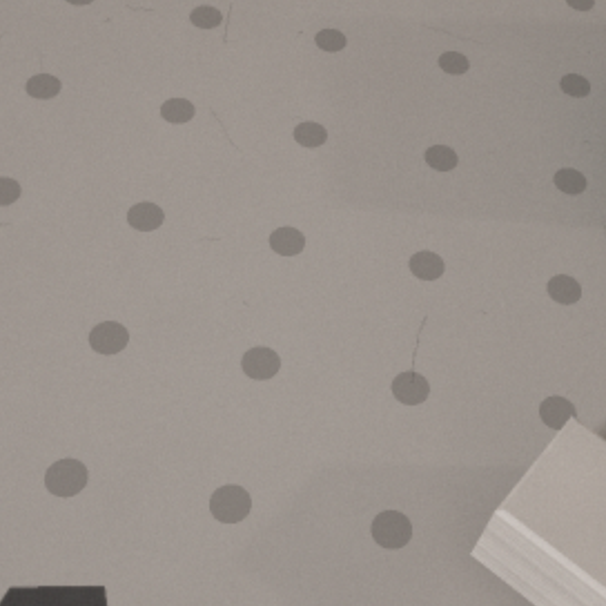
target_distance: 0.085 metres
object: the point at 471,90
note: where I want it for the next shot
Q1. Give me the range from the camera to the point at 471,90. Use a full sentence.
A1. Along the camera's viewing axis, the point at 471,90 is 0.338 metres out.

